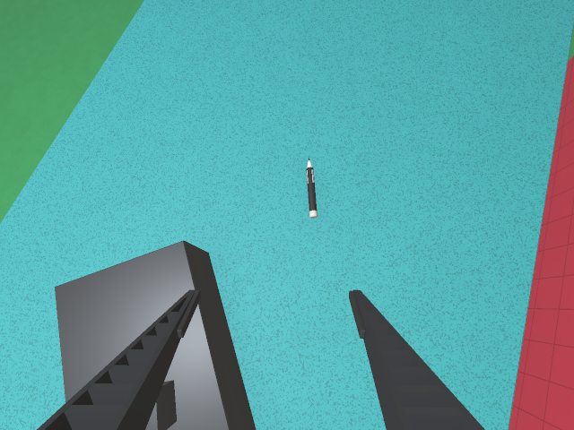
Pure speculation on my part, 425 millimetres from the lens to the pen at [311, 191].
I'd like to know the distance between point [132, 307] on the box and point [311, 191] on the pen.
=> 247 millimetres
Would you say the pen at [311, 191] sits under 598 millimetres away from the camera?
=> yes
